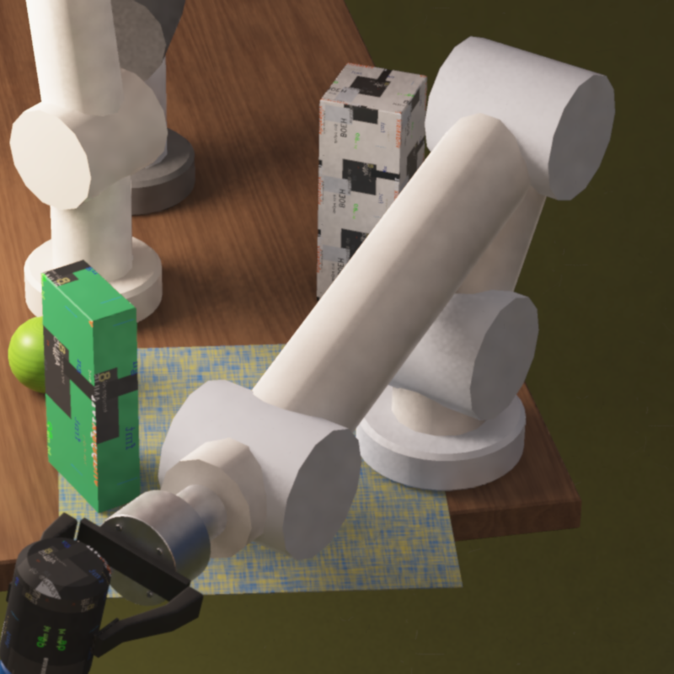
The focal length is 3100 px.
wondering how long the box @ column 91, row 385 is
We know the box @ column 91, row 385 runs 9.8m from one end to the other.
It looks closer to 0.19m, so I'd double-check that 9.8m.
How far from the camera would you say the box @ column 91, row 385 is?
2.3m.
